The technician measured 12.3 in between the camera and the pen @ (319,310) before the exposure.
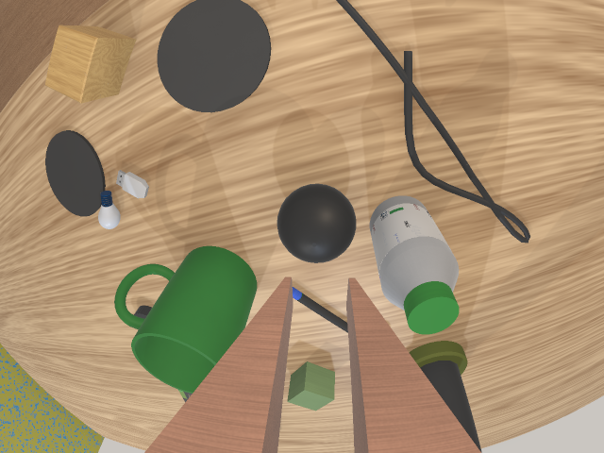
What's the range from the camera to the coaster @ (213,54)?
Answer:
7.9 in.
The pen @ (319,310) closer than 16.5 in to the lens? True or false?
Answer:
True
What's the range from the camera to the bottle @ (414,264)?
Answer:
The camera is 6.9 in from the bottle @ (414,264).
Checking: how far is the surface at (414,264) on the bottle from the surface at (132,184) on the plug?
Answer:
10.3 in
